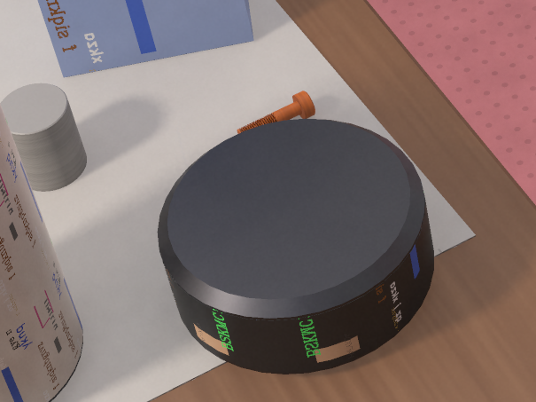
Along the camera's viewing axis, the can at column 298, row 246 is 0.6 m out.
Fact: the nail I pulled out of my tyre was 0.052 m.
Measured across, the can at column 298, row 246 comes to 0.082 m.
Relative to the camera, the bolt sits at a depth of 0.684 m.
